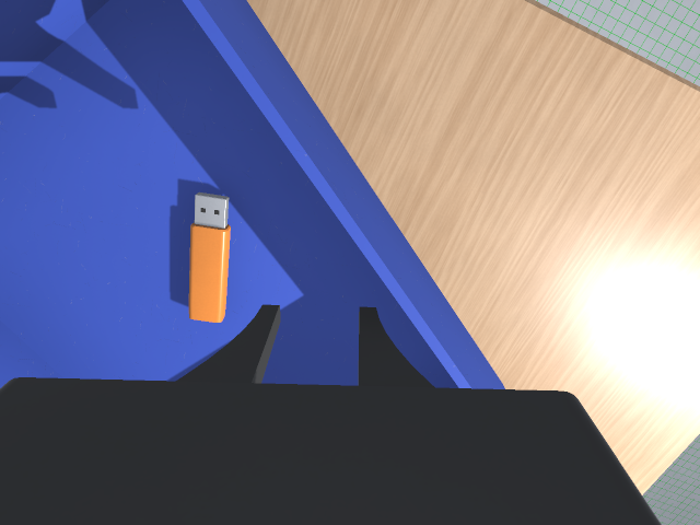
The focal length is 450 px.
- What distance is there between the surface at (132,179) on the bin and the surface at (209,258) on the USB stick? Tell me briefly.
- About 0.043 meters apart.
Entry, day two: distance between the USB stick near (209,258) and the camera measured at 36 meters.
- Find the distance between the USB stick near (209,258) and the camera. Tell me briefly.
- About 0.181 meters, going by the photo. Is 36 meters a typo?
